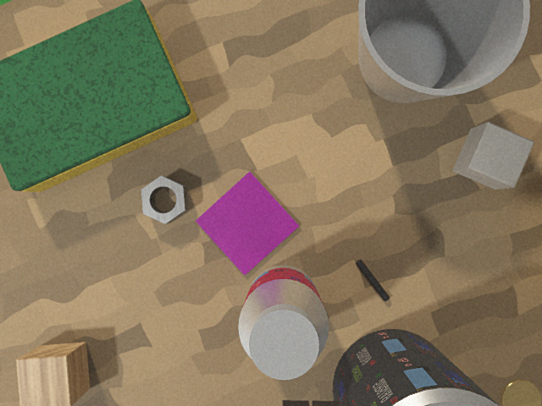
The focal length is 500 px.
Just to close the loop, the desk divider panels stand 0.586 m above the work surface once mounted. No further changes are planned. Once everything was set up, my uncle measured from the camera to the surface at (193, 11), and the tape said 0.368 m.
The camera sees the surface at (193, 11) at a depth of 0.368 m.
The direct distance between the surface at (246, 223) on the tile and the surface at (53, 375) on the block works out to 0.164 m.
